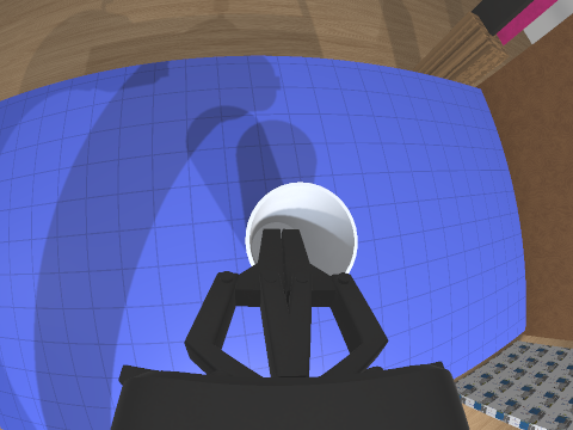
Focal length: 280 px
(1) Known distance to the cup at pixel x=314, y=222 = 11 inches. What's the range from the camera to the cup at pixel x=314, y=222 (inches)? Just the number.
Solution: 11
